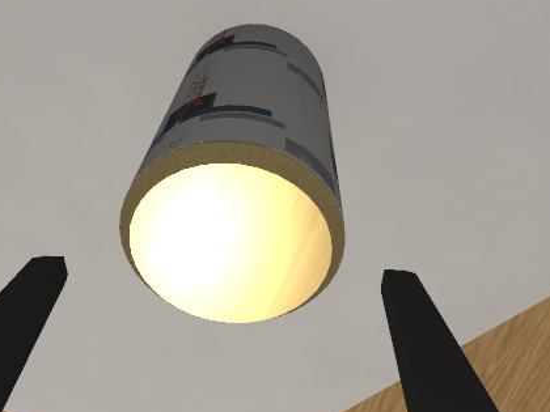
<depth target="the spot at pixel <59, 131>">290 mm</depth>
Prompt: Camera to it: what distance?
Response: That's 290 mm.

